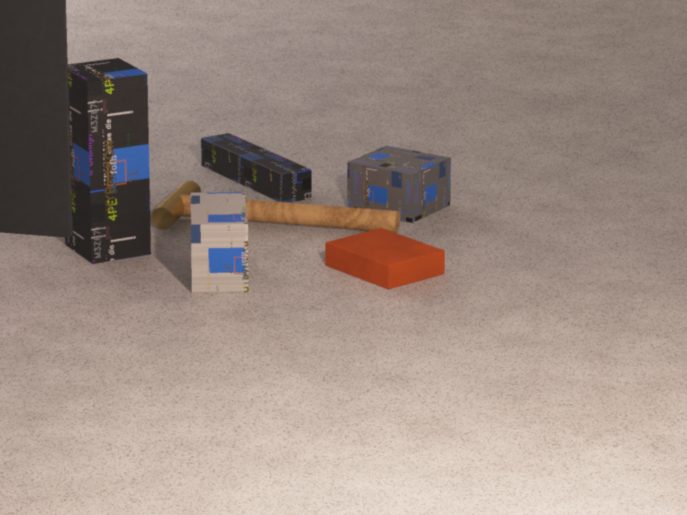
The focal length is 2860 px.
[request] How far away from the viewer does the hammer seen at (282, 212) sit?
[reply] ~3.3 meters.
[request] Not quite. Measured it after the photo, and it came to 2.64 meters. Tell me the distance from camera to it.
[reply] 2.64 meters.
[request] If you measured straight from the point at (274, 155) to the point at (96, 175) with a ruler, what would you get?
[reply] ~0.29 meters.
